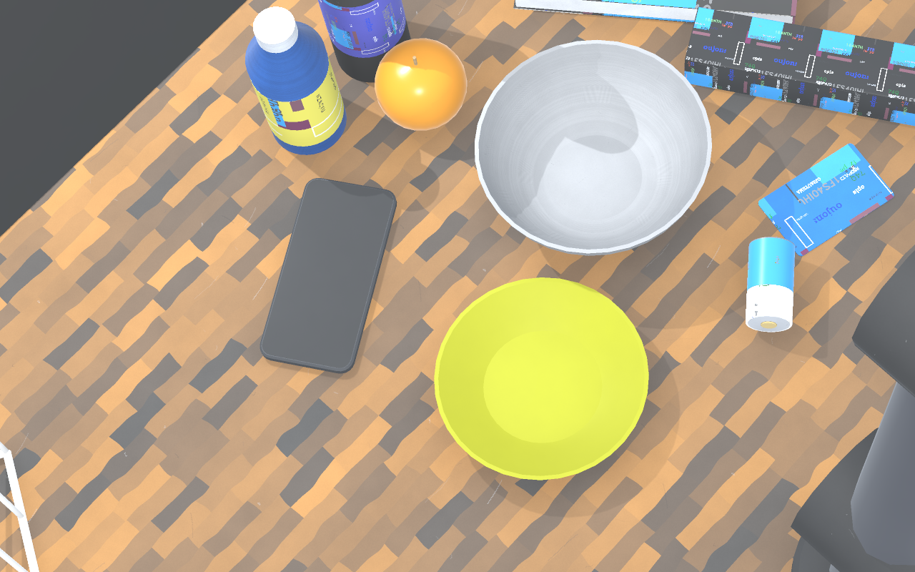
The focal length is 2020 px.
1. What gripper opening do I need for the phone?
I'd put it at 0.07 m.
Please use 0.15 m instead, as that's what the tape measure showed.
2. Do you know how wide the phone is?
0.15 m
